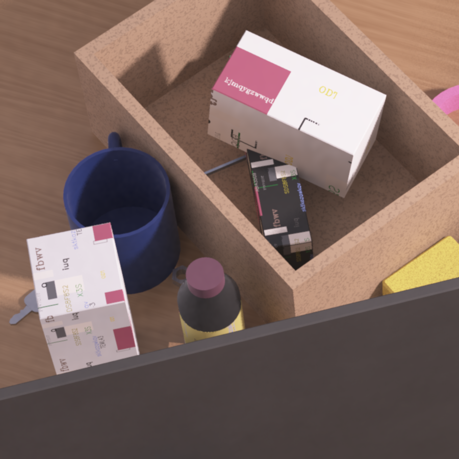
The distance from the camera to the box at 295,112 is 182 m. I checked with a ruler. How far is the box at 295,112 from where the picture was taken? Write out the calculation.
182 m can't be right, so I'll go by the picture.
True span ≈ 9.2 cm
Edges: (273, 157), (317, 63)
Span in pixels = √((317 − 273)² + (157 − 63)²) = 104 px
Focal length ≈ 2160 px
Distance from the camera = focal length × true span ÷ span in pixels = 2160 × 9.2 ÷ 104 = 191.1 cm
